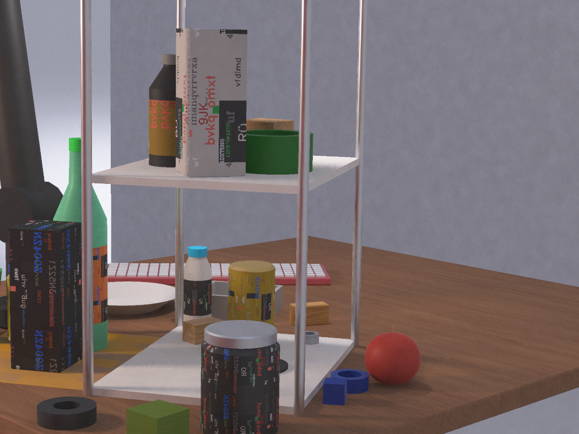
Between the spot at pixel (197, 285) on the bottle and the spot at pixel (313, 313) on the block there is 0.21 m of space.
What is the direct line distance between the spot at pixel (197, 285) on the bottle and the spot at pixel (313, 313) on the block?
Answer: 0.21 m
